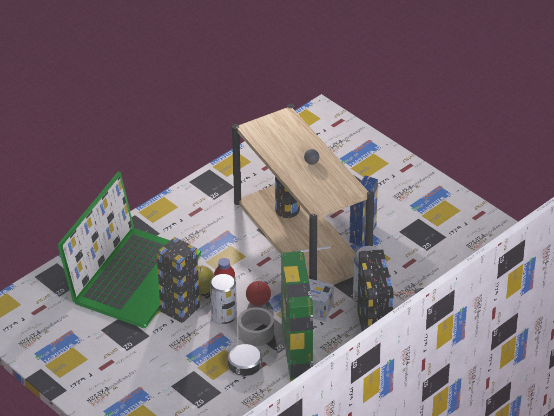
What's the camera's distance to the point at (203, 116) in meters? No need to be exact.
6.9 metres.
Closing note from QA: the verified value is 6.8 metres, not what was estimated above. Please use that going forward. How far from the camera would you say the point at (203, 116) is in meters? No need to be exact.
6.8 metres.
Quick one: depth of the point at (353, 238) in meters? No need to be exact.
5.4 metres.
